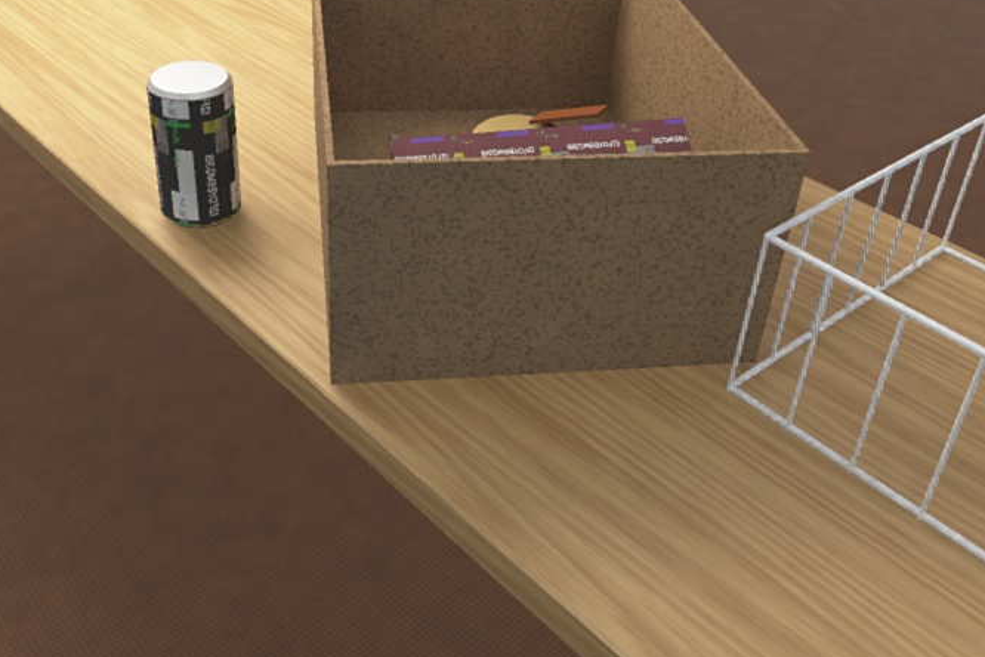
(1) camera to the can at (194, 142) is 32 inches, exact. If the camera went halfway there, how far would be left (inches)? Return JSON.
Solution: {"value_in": 16}
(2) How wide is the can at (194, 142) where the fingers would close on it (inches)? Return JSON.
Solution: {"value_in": 2.4}
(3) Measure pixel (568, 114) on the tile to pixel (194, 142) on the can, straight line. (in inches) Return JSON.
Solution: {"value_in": 12.9}
